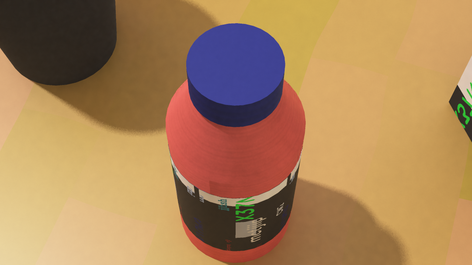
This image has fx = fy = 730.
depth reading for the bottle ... 23 cm
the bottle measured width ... 4.7 cm
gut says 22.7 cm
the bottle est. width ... 4.7 cm
